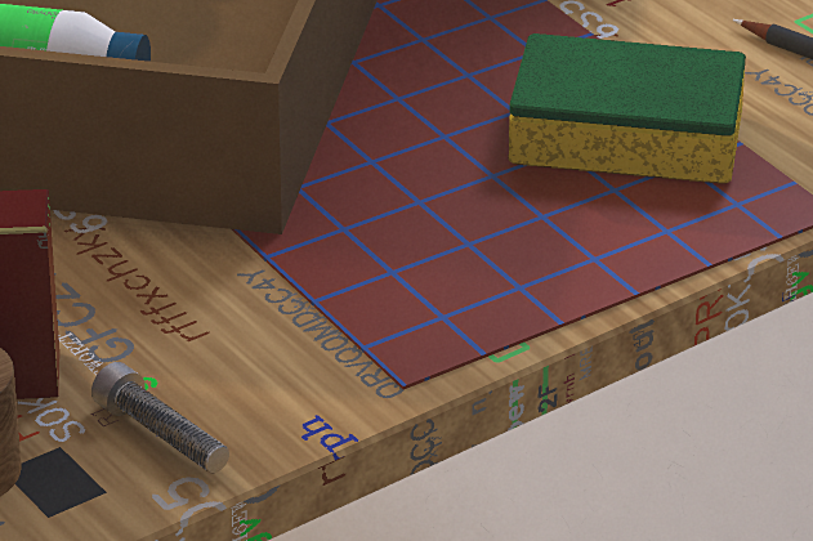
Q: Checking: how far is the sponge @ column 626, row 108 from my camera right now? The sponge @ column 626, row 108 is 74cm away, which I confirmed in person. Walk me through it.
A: Distance ≈ 74.0 cm (given)
There's nothing to calculate: the depth is 74.0 cm.
